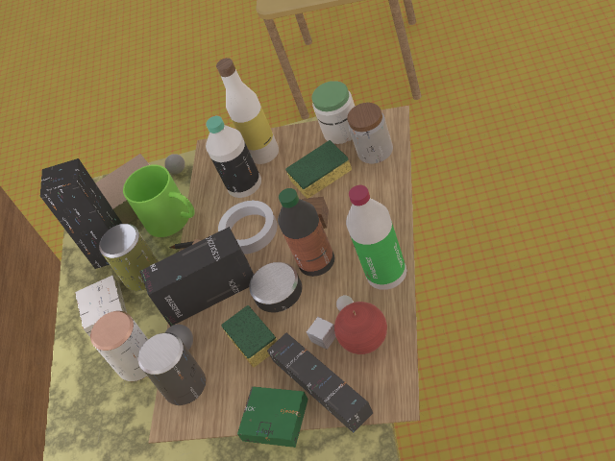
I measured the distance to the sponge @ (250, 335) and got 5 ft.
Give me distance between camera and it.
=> 5 ft
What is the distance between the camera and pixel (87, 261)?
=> about 6 ft
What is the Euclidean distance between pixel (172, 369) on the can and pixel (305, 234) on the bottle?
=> about 1 ft
